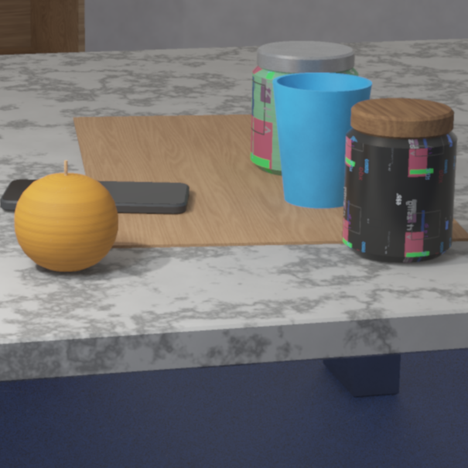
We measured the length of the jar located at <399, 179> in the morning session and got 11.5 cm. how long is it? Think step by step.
Physical span: about 11.5 cm (from the question)
No estimate is needed, so the answer is 11.5 cm.
